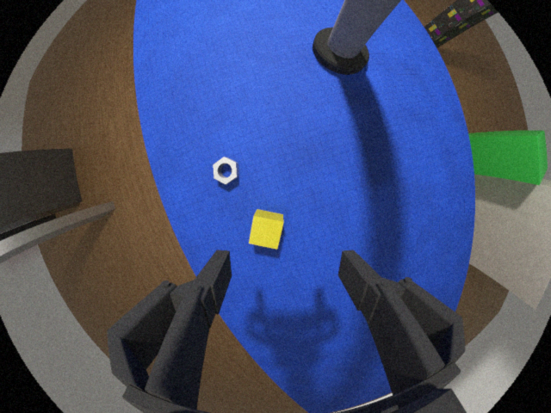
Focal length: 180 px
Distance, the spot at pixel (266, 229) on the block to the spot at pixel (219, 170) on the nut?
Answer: 0.103 m
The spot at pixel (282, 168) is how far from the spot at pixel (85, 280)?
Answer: 2.643 m
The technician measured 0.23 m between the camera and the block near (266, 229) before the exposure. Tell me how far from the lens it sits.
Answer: 0.23 m
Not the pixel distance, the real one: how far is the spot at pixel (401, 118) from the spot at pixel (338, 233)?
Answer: 0.22 m
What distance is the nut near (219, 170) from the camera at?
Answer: 0.243 m
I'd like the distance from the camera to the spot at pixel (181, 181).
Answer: 0.257 m
